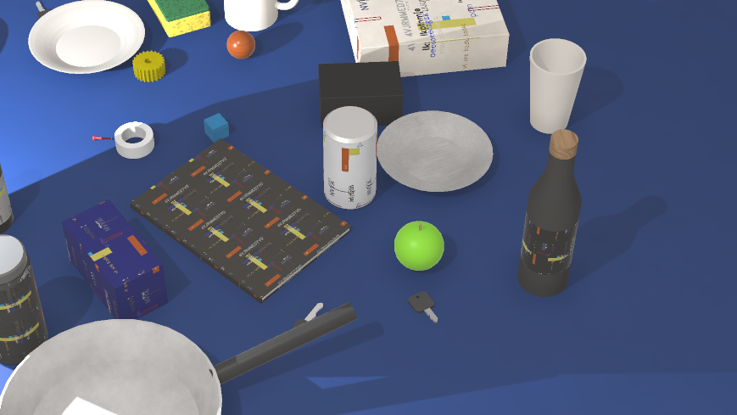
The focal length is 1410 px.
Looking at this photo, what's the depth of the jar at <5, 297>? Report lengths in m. around 1.51 m
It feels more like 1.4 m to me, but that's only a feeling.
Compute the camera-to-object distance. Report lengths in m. around 1.51 m
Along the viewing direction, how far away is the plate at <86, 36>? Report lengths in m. around 1.99 m
